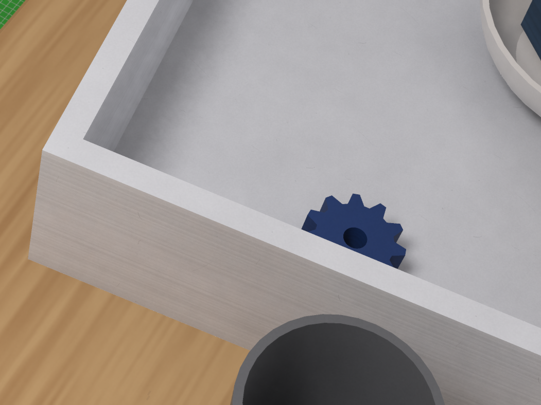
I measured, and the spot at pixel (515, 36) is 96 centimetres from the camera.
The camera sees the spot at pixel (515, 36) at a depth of 96 centimetres.
